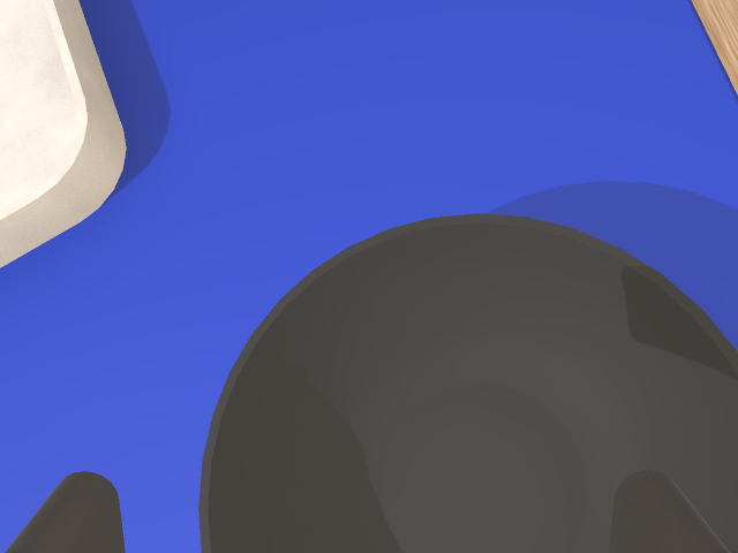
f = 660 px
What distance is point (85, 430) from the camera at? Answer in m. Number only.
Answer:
0.259
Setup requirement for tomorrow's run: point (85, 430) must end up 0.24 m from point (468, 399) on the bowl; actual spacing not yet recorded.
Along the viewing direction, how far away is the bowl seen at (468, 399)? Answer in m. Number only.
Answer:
0.218
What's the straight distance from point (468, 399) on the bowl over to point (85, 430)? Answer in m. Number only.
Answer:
0.152
